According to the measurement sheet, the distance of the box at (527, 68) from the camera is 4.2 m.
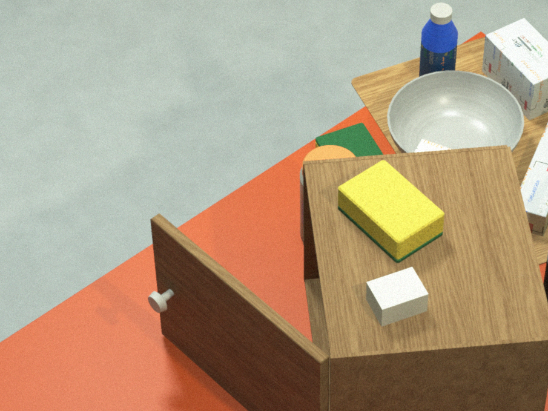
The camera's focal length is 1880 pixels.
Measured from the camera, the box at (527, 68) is 4.2 m away.
